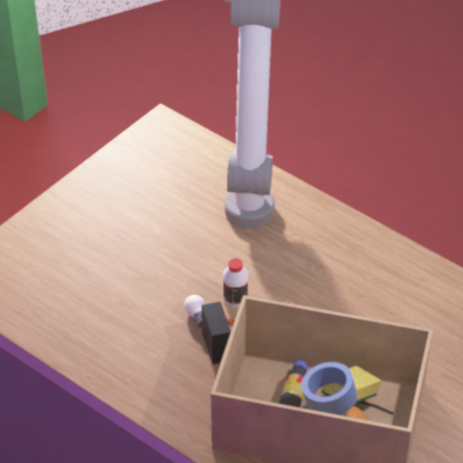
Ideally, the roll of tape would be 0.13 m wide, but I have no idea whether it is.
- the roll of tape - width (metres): 0.1
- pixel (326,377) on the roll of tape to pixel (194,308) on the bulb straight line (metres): 0.38
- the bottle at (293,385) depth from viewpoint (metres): 2.93
